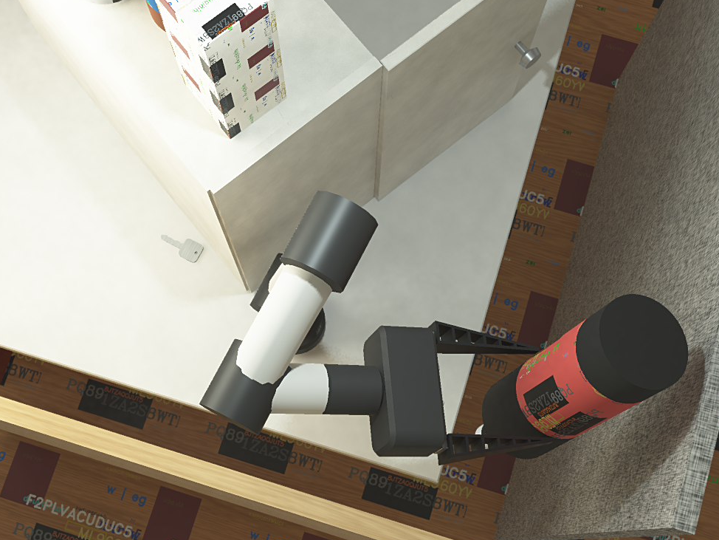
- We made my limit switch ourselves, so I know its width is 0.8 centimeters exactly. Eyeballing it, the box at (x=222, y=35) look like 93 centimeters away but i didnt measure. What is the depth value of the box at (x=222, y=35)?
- about 87.5 centimeters
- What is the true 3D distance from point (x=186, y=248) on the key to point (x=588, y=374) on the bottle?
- about 65.7 centimeters
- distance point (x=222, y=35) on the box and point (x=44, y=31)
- about 63.4 centimeters
